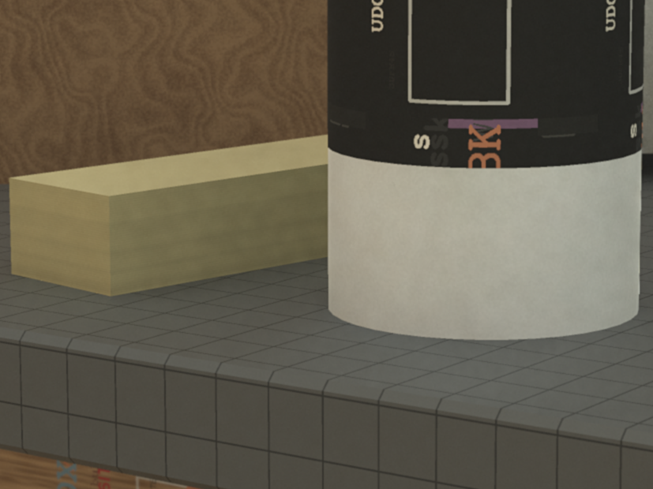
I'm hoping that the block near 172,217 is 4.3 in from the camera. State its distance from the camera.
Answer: 25.2 in.
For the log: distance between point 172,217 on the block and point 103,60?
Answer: 6.6 in.
